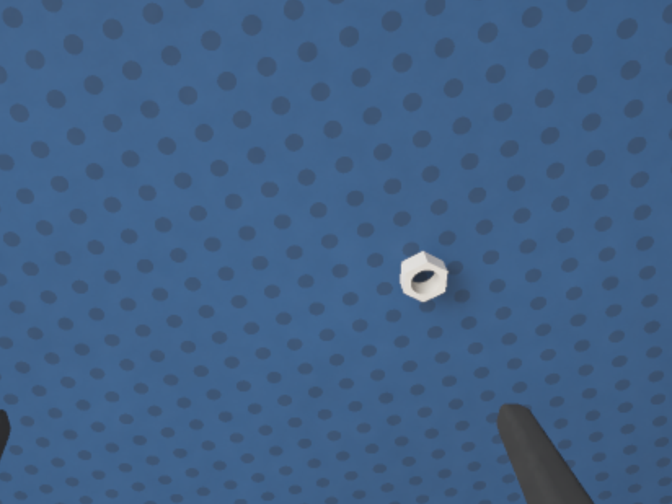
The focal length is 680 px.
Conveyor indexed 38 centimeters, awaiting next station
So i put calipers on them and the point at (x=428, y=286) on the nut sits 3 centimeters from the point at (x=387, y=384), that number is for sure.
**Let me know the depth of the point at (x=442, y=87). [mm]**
That's 128 millimetres.

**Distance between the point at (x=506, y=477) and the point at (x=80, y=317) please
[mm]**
118 millimetres

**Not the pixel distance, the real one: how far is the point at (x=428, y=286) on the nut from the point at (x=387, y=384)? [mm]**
30 millimetres, as you mentioned.

